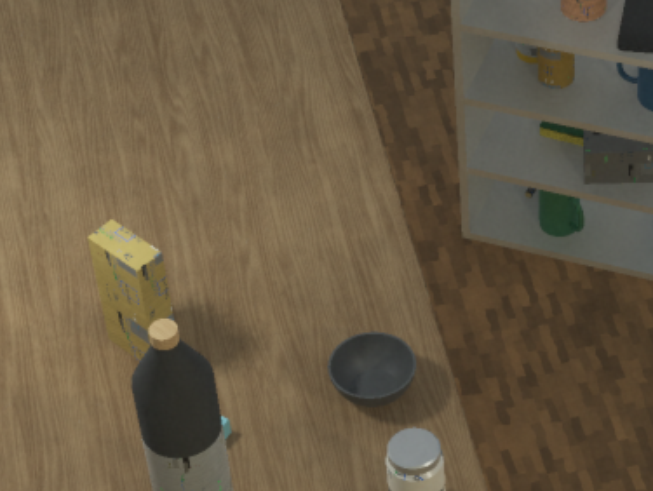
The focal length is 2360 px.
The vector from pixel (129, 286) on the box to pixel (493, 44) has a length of 1.46 m.
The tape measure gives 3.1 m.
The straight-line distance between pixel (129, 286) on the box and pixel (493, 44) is 3.1 m.
